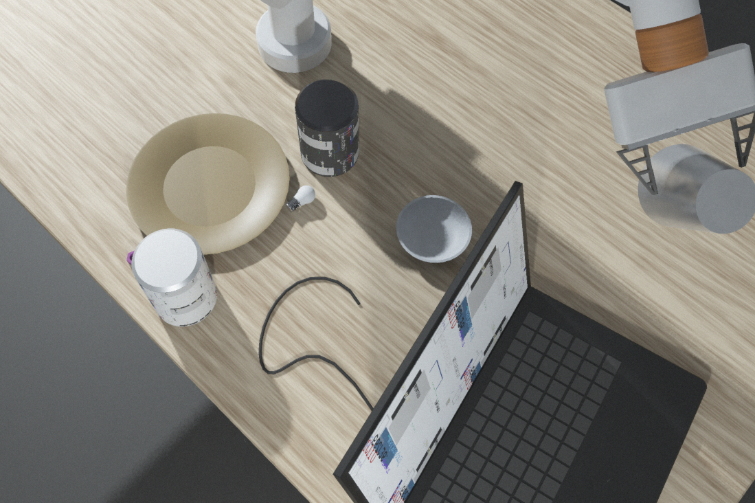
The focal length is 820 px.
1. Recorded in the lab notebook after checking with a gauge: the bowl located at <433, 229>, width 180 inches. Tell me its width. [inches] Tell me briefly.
It looks closer to 3.5 inches, so I'd double-check that 180 inches.
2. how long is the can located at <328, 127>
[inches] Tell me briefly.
About 4.8 inches, I think.
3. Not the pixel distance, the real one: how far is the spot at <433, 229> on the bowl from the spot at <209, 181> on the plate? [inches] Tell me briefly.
Roughly 11.3 inches.
